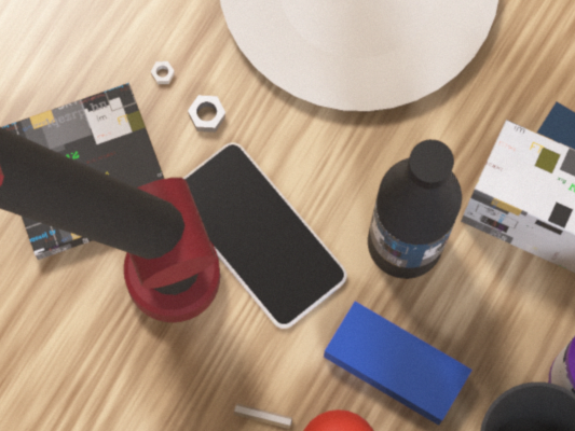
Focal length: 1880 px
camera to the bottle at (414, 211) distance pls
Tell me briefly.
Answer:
1.31 meters or so.
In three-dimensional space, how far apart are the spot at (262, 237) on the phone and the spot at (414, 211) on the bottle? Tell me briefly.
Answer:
Around 0.19 meters, point to point.
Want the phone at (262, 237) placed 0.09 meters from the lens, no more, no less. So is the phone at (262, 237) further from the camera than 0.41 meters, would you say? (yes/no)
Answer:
yes
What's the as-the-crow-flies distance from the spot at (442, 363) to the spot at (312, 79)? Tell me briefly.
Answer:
0.25 meters
